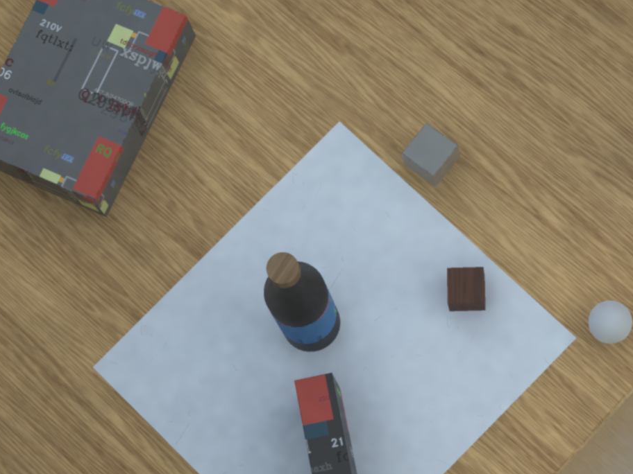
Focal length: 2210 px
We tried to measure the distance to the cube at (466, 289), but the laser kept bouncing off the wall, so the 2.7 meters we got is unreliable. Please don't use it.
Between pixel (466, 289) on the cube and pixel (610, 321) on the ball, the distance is 0.15 meters.
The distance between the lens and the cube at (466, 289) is 2.2 meters.
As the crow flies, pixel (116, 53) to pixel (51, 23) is 0.08 meters.
